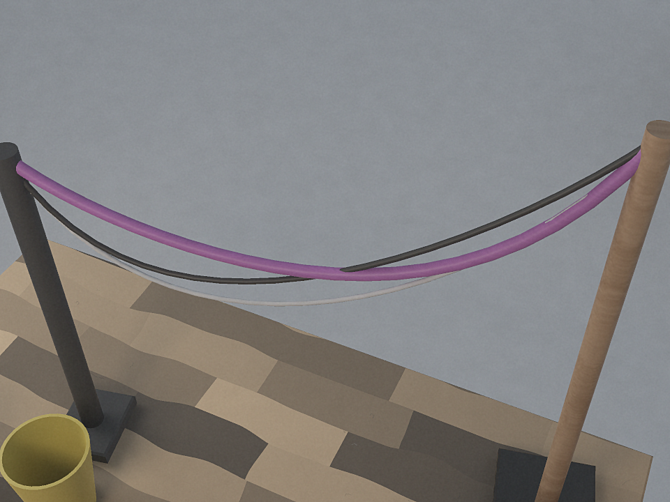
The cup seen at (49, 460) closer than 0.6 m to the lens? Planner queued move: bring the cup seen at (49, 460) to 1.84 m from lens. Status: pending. No.
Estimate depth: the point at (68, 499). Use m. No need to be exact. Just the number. 0.71
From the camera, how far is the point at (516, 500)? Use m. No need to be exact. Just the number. 0.75
